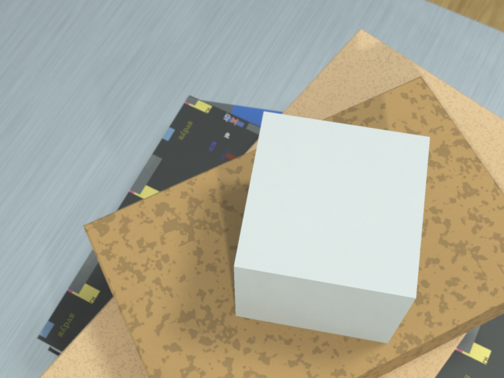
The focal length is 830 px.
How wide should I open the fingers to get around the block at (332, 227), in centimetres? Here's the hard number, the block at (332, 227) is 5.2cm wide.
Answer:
5.2cm
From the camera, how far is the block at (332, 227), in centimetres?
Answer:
around 24.4cm
